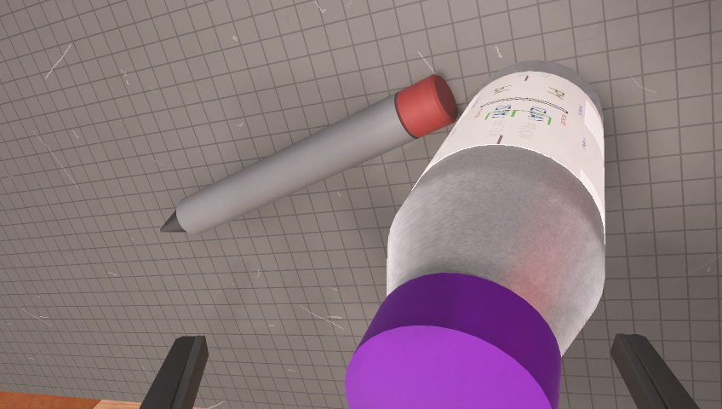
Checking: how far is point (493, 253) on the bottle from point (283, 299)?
18.4 centimeters
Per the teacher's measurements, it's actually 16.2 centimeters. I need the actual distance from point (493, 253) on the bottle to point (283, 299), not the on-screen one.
16.2 centimeters
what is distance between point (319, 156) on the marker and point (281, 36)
4 centimeters
